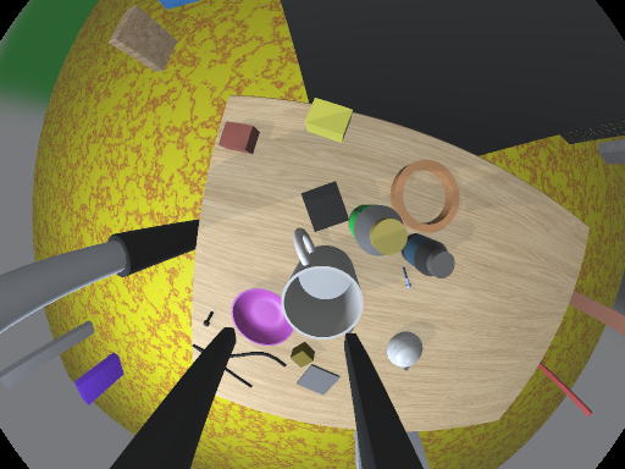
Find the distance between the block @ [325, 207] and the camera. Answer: Roughly 25.1 cm.
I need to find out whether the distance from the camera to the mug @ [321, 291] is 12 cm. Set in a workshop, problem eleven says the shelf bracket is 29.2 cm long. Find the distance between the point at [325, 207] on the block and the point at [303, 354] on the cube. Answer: Straight line: 22.8 cm.
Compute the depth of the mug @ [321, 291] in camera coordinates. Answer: I'd say 32.5 cm.
